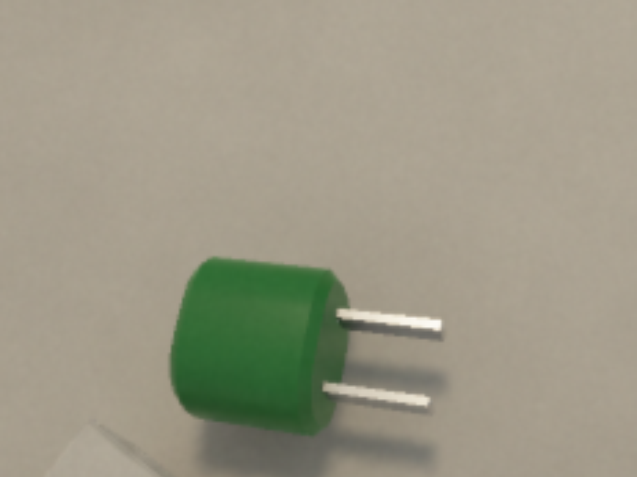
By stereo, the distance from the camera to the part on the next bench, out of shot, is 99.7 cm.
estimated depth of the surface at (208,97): 20.3 cm
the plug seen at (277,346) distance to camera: 15.1 cm
